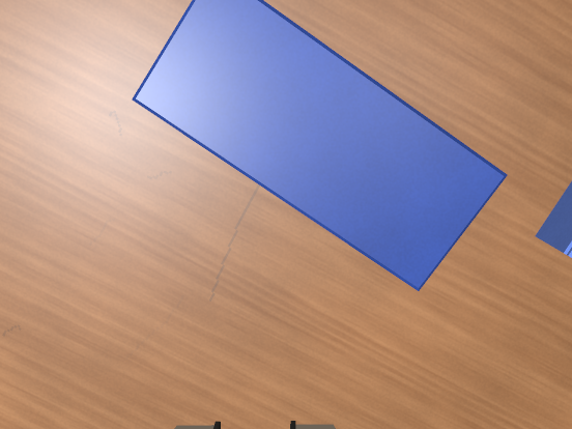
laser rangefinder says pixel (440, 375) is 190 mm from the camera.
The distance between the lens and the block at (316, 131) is 151 mm.
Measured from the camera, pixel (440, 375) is 190 mm away.
